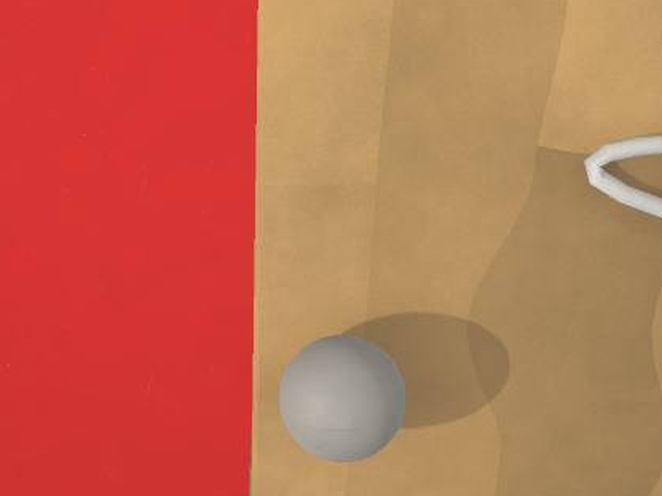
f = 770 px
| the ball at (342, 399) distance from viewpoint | 23.8 cm |
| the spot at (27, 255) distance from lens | 119.6 cm |
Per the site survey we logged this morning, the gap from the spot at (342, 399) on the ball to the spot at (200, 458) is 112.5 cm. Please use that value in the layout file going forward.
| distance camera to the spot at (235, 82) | 116.6 cm |
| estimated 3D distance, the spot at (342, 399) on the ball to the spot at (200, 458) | 112.5 cm |
